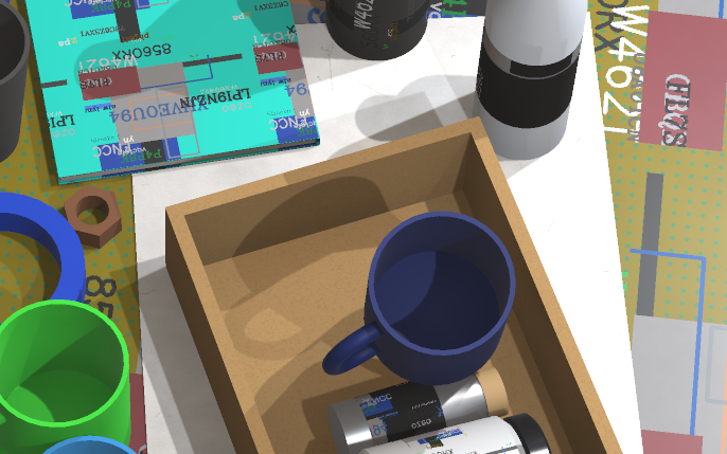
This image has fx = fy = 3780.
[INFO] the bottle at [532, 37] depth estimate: 2.2 meters
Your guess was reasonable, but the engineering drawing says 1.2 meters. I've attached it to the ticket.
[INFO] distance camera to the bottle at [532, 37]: 1.2 meters
